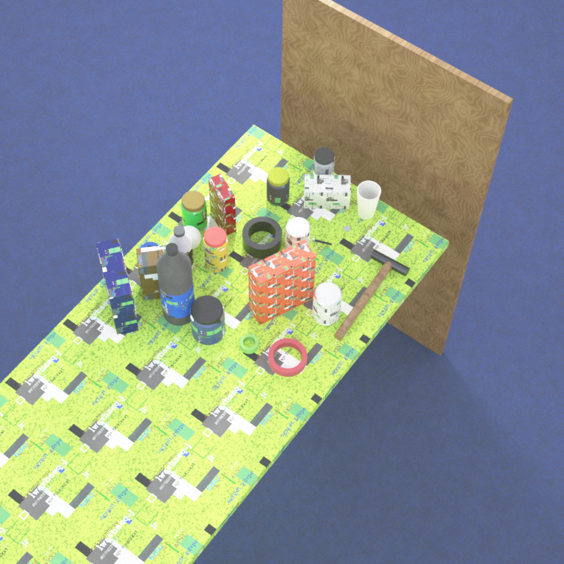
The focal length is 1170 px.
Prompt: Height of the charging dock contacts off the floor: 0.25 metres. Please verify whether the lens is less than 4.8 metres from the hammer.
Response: Yes

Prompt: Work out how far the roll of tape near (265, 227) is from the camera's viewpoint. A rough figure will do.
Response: 3.3 metres

